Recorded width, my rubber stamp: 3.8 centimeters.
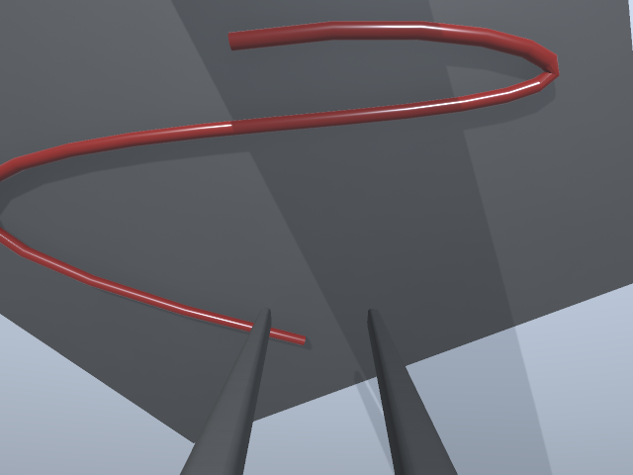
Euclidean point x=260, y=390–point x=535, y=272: 21.2 centimeters
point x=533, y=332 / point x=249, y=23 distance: 25 centimeters
